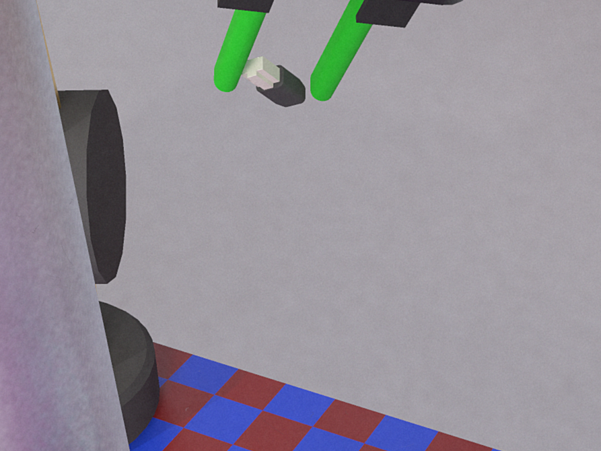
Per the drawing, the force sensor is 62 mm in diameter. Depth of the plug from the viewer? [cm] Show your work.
Physical size ≈ 1.6 cm
Edge pixels: (264, 95), (285, 68)
Apparent size = √((285 − 264)² + (95 − 68)²) = 34 px
Focal length ≈ 1330 px
Distance from the camera = focal length × physical size / apparent size = 1330 × 1.6 / 34 = 62.6 cm
